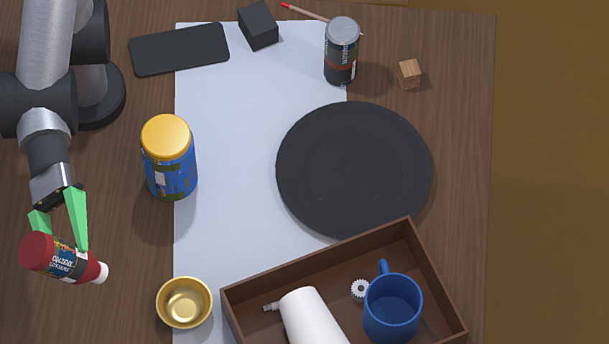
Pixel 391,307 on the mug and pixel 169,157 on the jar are 0.39 m apart.
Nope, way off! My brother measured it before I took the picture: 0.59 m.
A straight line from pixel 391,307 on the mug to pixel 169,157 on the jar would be 0.59 m long.
